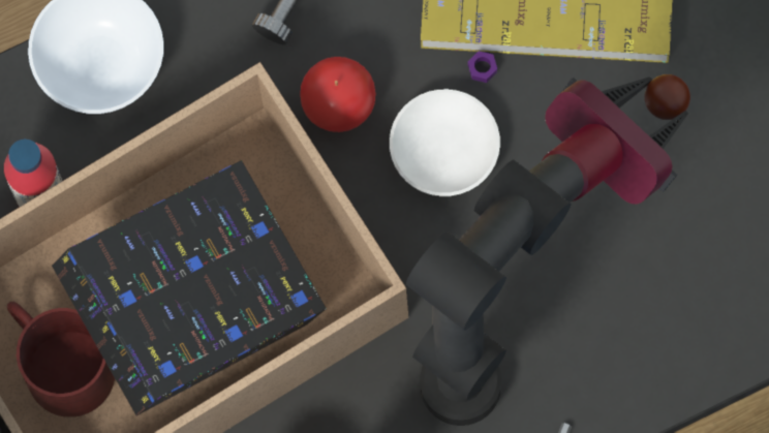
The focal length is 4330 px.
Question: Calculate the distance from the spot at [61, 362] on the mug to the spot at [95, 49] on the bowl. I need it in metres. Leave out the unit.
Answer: 0.31

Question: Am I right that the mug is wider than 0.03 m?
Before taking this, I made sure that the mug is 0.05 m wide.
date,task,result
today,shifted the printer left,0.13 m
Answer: yes

